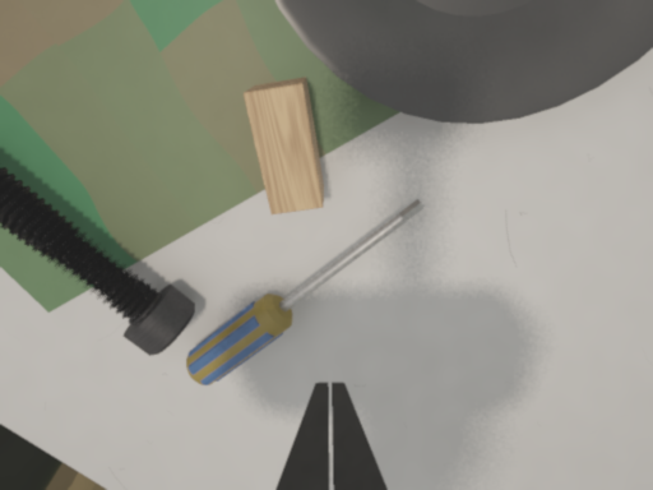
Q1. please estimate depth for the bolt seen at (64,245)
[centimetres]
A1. 17.6 centimetres

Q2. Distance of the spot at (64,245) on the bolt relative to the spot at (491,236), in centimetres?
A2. 18.8 centimetres

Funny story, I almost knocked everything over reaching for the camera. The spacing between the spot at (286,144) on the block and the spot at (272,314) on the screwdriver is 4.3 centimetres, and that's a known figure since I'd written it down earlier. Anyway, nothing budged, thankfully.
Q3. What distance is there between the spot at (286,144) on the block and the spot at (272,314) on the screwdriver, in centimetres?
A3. 4.3 centimetres

